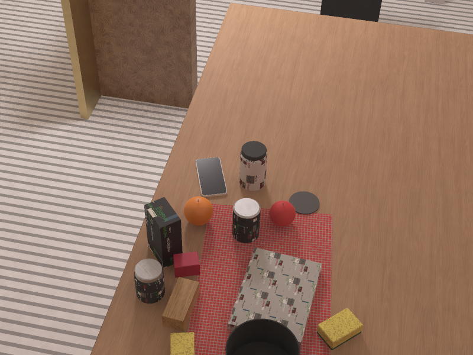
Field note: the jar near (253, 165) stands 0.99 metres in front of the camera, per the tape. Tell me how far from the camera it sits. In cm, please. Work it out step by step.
Distance from the camera ≈ 99.0 cm (your figure)
No estimate is needed, so the answer is 99.0 cm.
